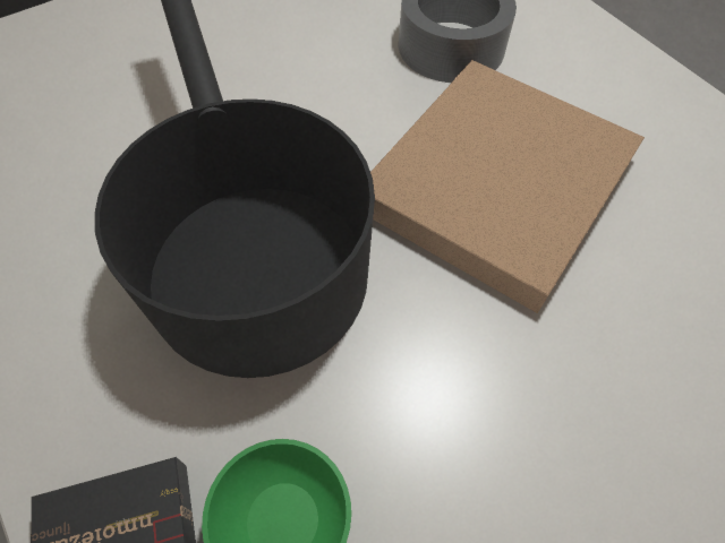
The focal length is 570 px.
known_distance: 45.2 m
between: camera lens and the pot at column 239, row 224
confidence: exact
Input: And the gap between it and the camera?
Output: That 45.2 m doesn't fit this picture. I'd estimate 45.2 centimeters.
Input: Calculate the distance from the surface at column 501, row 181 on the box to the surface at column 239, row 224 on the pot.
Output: 20.8 centimeters
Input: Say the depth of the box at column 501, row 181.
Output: 44.5 centimeters
